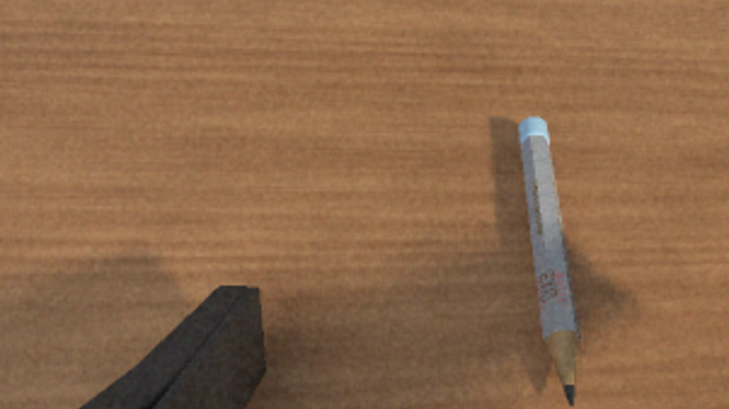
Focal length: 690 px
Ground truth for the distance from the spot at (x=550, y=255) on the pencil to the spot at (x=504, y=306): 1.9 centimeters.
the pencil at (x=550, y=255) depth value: 18.9 centimeters
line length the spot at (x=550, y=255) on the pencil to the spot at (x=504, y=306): 1.9 centimeters
